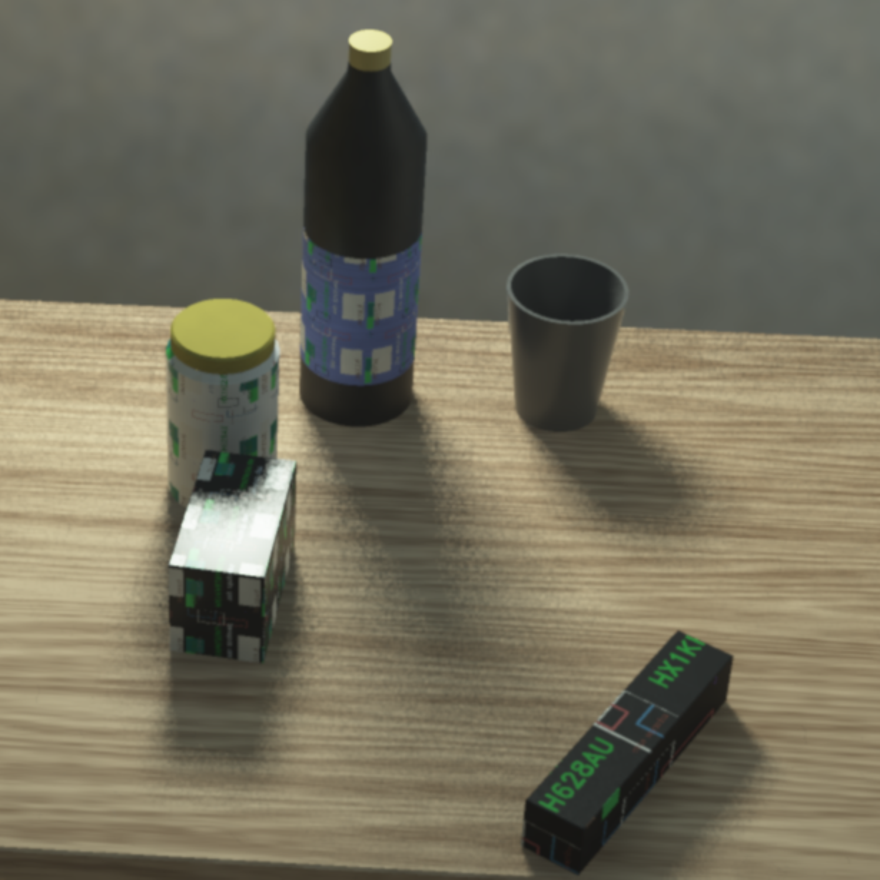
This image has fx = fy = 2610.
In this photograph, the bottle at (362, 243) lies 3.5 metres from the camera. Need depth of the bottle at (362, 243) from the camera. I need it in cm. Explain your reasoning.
Distance from the camera ~ 350.0 cm (from the question)
No estimate is needed, so the answer is 350.0 cm.
